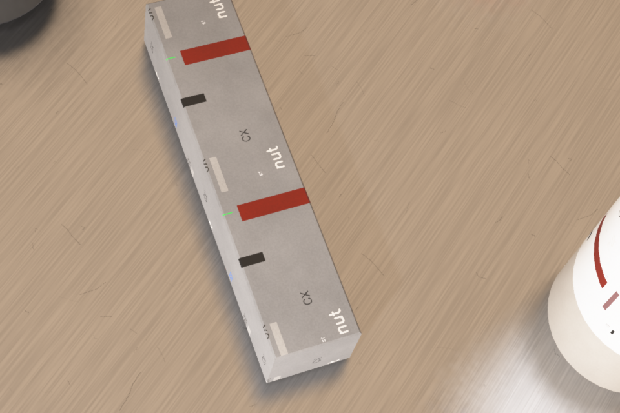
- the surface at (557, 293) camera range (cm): 65
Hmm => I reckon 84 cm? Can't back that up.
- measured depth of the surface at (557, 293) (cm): 65
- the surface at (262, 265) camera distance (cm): 62
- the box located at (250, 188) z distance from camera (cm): 63
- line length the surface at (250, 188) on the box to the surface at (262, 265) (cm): 4
